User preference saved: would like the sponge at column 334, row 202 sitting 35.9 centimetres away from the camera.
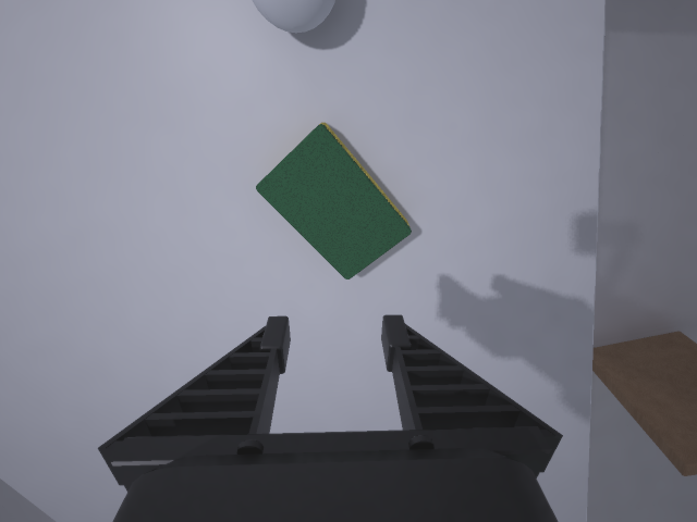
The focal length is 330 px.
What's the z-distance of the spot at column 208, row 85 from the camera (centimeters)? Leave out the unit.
24.5
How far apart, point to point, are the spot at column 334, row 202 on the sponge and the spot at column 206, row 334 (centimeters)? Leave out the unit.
21.1
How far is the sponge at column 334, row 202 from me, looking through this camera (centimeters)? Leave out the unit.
25.8
